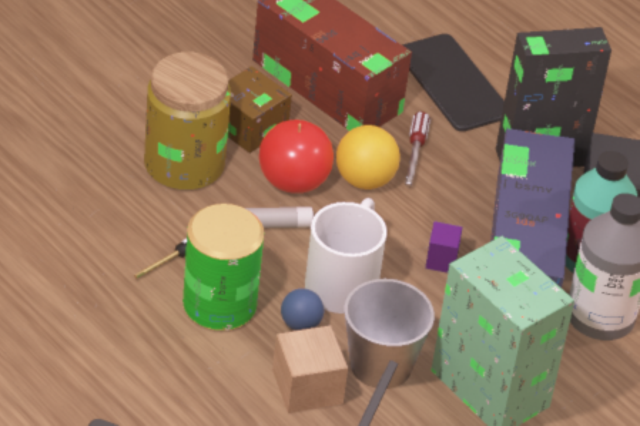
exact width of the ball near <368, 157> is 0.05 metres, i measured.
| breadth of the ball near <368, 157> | 0.05 metres |
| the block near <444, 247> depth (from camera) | 1.82 metres |
